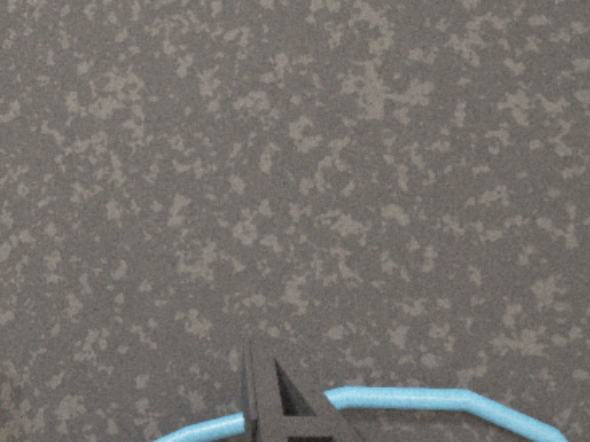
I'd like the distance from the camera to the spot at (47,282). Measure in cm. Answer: 13.1 cm, roughly.
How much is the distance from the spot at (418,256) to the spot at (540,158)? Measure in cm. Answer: I'd say 2.6 cm.
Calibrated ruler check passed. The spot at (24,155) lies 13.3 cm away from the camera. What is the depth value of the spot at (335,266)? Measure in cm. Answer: It's 12.8 cm away.
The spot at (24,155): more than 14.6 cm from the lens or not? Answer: No.
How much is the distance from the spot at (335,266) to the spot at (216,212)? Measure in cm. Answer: It comes to 2.3 cm.
